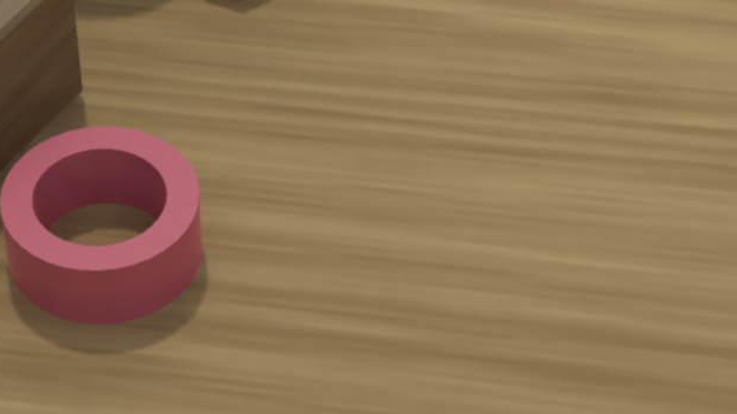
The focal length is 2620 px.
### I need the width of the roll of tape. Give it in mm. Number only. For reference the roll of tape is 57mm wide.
57

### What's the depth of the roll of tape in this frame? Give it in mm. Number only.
748

